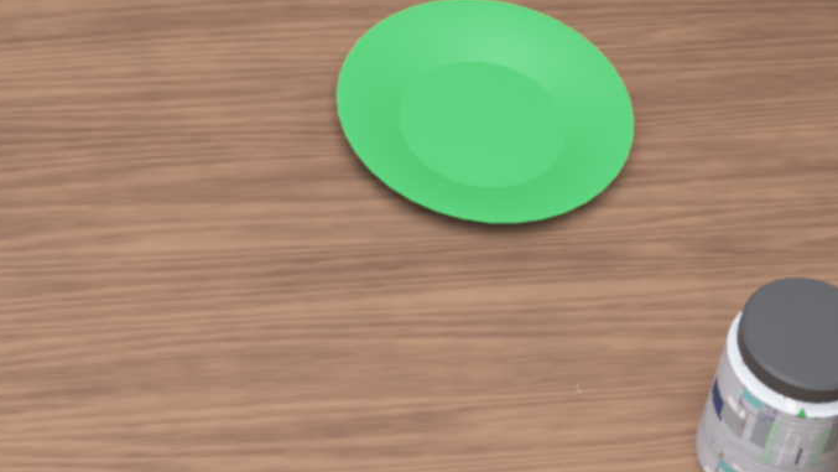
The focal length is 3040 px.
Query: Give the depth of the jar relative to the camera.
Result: 5 ft.
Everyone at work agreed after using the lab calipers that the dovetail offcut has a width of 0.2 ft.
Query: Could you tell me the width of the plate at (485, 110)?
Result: 0.6 ft.
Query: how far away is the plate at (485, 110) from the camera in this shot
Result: 5.8 ft.
